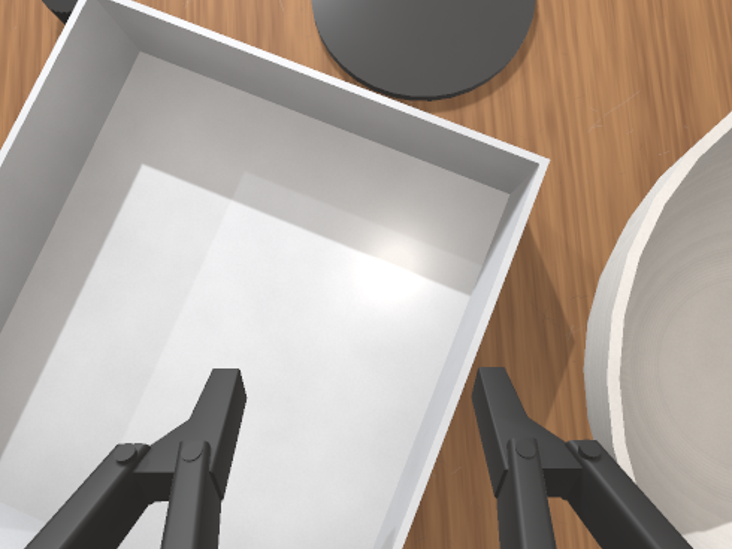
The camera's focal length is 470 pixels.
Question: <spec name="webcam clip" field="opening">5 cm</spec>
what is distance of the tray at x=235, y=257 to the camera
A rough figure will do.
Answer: 19 cm or so.

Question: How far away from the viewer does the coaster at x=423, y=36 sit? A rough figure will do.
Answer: 20 cm, roughly.

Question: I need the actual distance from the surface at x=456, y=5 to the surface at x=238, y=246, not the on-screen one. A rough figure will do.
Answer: The distance is about 14 cm.

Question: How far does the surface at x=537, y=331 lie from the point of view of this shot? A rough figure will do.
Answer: About 19 cm from the camera.

